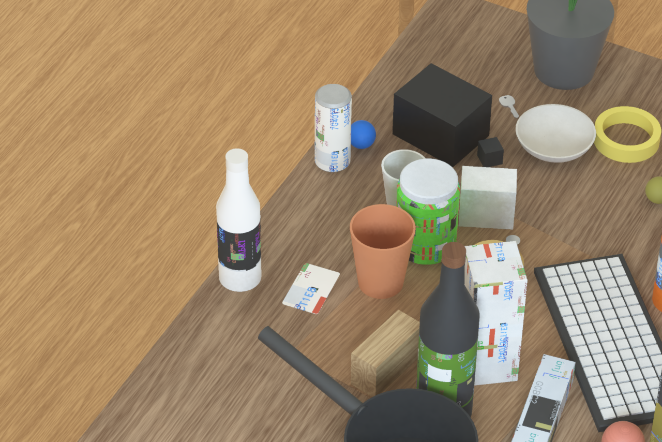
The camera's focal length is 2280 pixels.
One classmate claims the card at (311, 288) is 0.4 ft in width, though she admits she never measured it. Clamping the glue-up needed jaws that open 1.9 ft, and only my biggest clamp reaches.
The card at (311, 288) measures 0.2 ft across.
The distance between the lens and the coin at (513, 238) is 10.7 ft.
